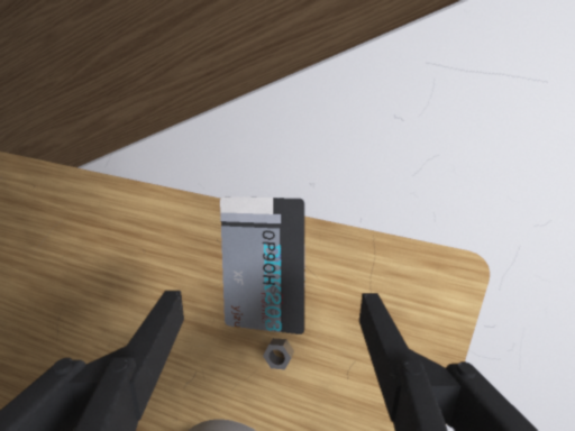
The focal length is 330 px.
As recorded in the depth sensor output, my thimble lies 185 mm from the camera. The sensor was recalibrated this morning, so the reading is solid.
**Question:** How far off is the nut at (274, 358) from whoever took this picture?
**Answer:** 213 mm

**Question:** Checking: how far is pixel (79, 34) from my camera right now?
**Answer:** 1135 mm

